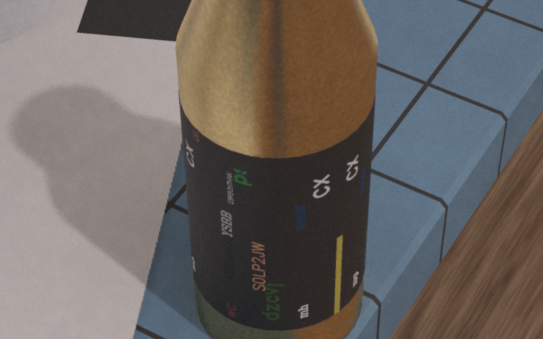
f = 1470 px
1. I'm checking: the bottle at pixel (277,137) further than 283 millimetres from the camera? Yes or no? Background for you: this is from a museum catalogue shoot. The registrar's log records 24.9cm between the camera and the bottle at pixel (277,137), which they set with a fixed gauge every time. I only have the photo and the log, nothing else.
no
